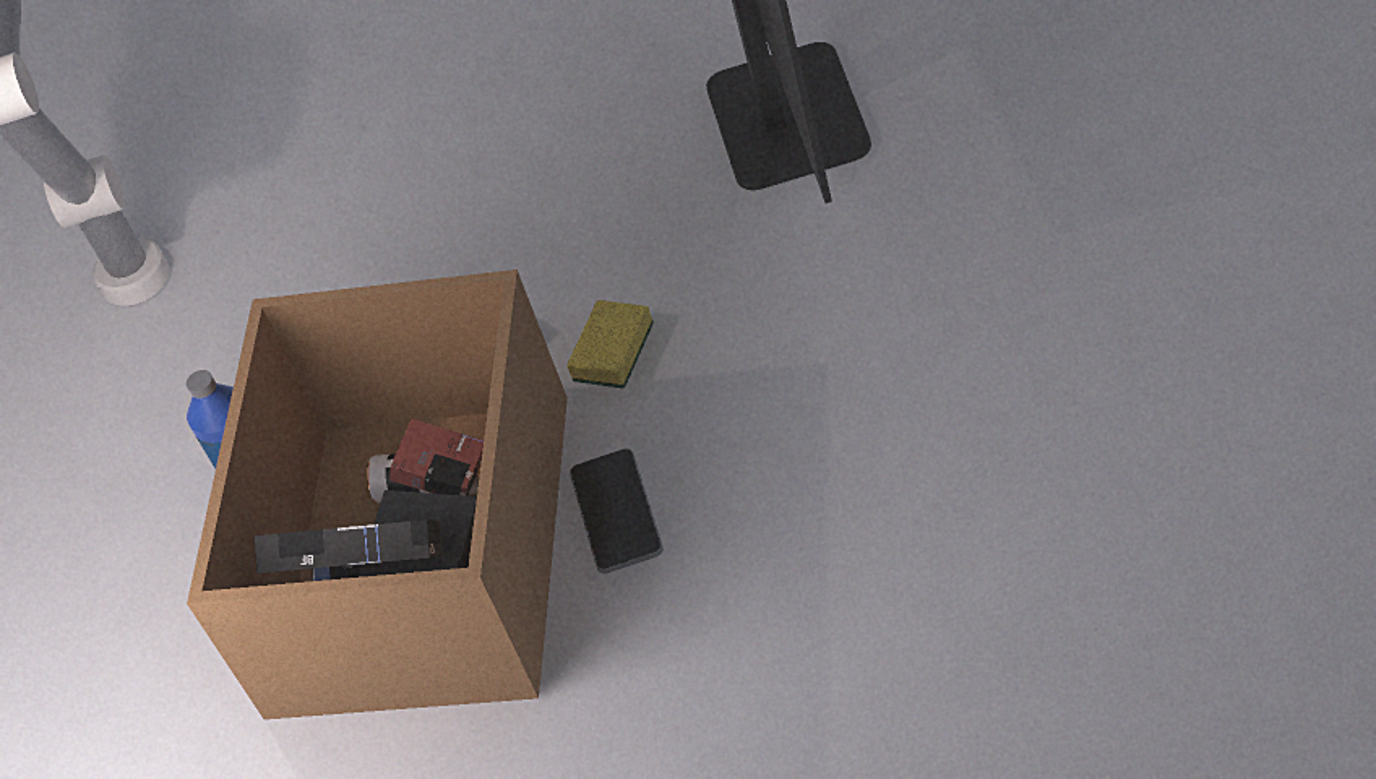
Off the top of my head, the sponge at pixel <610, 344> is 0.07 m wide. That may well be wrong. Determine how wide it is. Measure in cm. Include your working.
Distance from the camera ~ 260.1 cm
Edge pixels: (583, 331), (638, 356)
Apparent span = sqrt((638 - 583)**2 + (356 - 331)**2) = 60 px
Focal length ~ 2280 px
Physical span = distance from the camera * apparent span / focal length = 260.1 * 60 / 2280 = 6.8 cm
